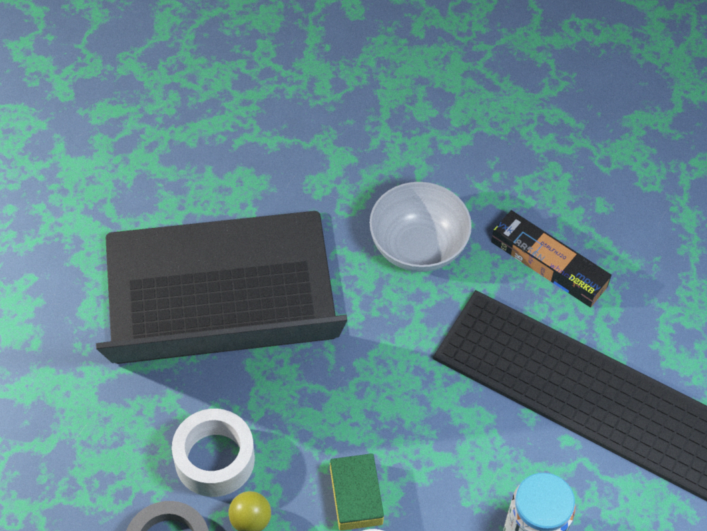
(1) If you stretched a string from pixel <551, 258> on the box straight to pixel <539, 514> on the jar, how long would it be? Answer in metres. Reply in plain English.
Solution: Straight-line distance, pixel <551, 258> on the box to pixel <539, 514> on the jar: 0.45 meters.
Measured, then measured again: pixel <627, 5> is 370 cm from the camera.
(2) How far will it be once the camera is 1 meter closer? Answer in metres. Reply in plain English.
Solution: It works out to 2.7 meters.
